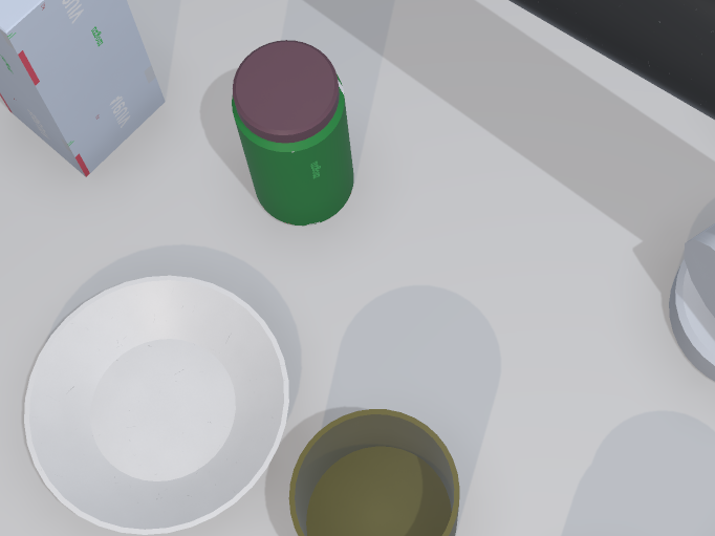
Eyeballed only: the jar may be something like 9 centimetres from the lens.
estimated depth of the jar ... 83 centimetres
